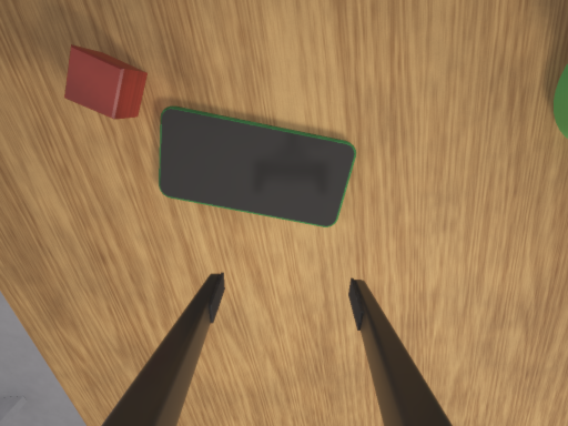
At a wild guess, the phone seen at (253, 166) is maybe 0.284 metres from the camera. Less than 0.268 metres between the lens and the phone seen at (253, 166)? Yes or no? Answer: Yes.
